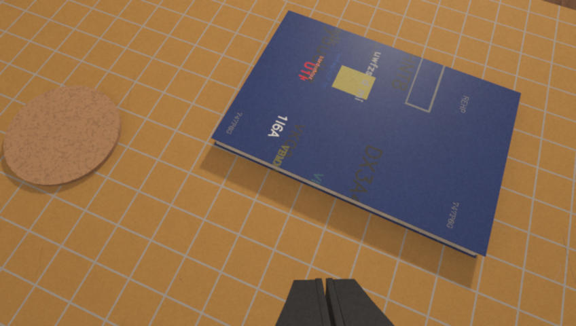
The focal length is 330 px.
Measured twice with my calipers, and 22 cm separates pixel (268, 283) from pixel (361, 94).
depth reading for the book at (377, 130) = 34 cm
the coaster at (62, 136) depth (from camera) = 35 cm
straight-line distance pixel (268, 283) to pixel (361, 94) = 22 cm
